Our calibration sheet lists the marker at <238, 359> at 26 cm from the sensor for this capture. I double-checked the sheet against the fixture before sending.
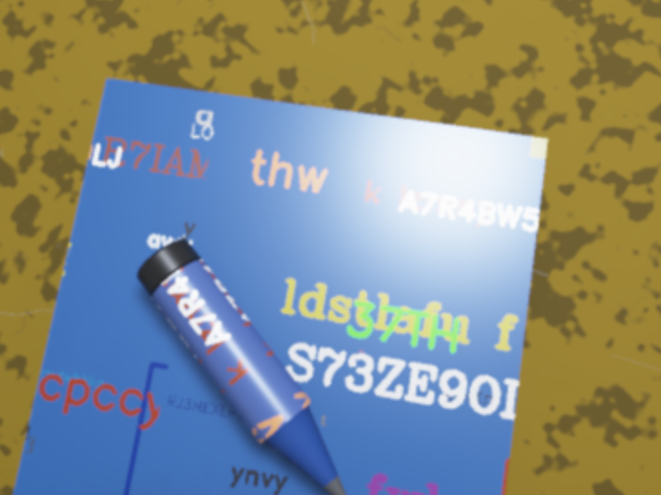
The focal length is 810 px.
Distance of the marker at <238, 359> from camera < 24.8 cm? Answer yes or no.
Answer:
no
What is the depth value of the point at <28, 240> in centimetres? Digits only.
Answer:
31
